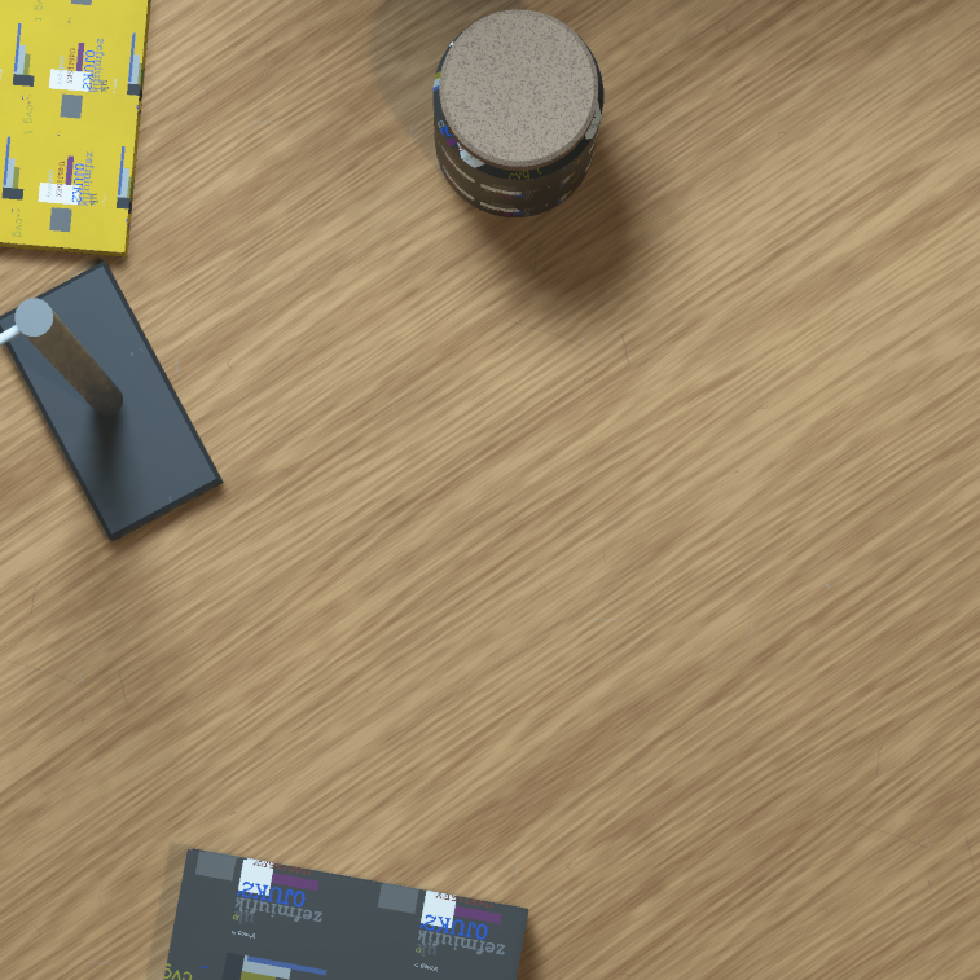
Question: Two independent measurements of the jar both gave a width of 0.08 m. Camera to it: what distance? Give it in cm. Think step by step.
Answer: True span = 8.0 cm (from the question)
Endpoints: (434, 113), (601, 113)
Apparent span = 601 − 434 = 167 px
Focal length ≈ 4100 px
Distance from the camera = focal length × true span / apparent span = 4100 × 8.0 / 167 = 196.4 cm
